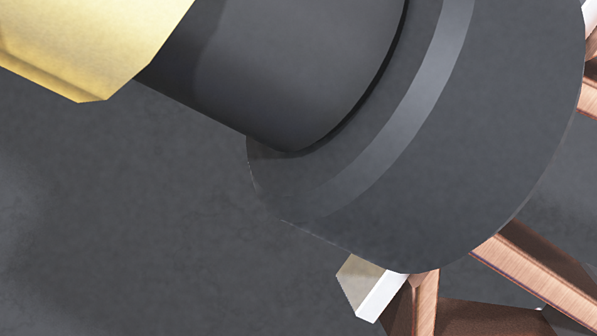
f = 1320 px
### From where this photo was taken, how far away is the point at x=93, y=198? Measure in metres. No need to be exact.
0.58

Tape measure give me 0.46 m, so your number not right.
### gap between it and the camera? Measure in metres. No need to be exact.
0.46

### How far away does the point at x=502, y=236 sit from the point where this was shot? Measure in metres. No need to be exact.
0.23

